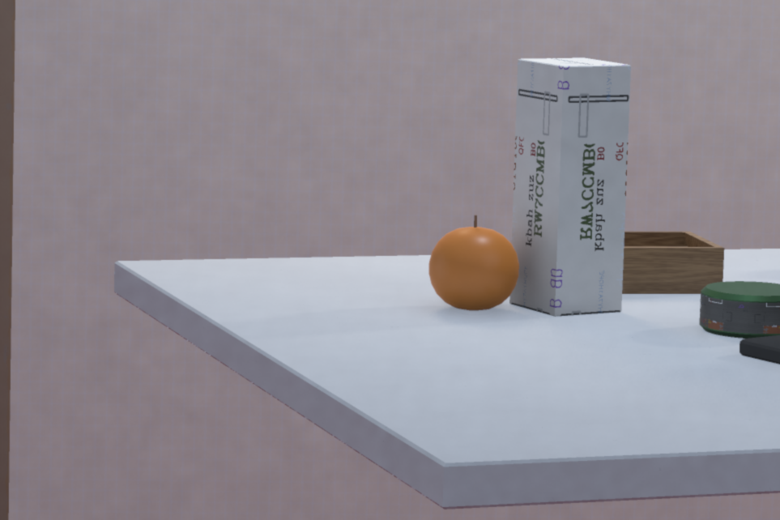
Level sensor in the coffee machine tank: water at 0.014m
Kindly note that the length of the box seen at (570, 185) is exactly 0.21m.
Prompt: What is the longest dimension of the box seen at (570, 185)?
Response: 0.21m.

